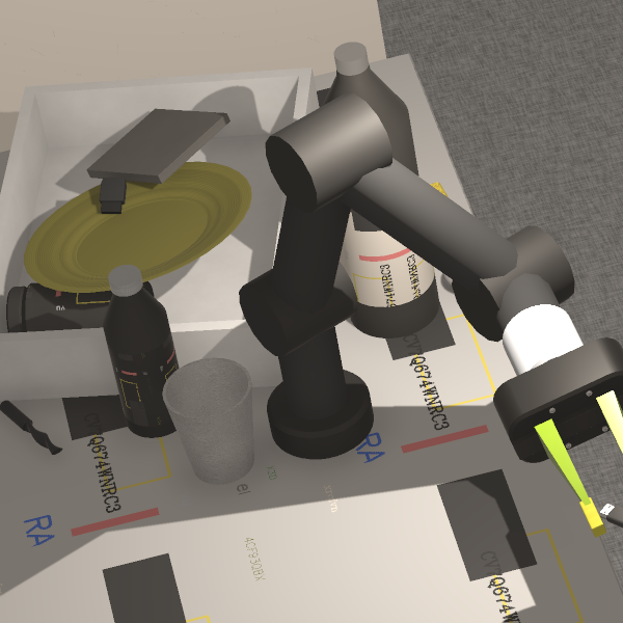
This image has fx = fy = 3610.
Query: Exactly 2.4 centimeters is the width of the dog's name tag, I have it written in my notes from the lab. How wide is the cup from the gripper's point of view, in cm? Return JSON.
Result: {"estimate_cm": 7}
